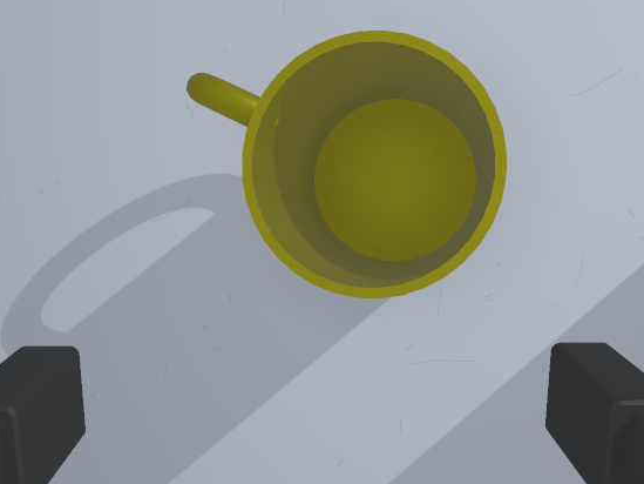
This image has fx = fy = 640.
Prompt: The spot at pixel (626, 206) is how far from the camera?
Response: roughly 25.3 centimetres

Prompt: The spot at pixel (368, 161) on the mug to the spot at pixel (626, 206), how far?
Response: roughly 10.4 centimetres

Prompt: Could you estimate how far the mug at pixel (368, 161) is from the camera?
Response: roughly 26.7 centimetres

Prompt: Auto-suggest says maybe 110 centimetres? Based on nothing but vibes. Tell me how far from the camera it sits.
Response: roughly 26.7 centimetres

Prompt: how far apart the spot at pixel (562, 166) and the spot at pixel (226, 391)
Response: roughly 17.3 centimetres

